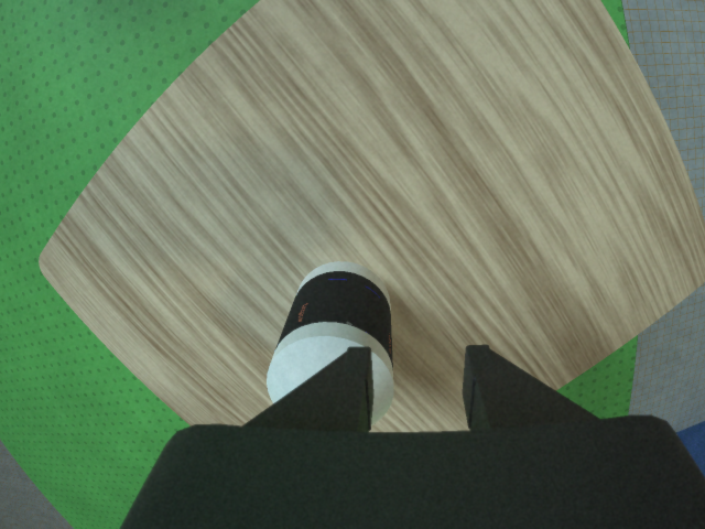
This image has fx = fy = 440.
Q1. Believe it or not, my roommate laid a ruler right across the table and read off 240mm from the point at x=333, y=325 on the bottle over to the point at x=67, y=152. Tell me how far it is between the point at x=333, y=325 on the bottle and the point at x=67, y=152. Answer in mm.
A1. 240mm

